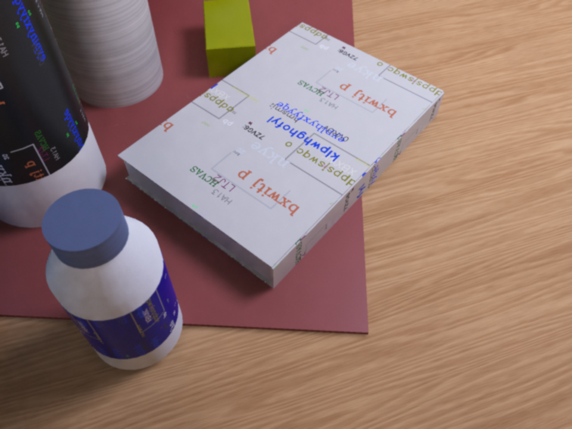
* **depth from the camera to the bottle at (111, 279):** 210mm
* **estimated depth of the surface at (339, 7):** 464mm
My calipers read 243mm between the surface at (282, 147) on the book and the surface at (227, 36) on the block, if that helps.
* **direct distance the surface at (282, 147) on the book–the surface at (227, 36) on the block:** 243mm
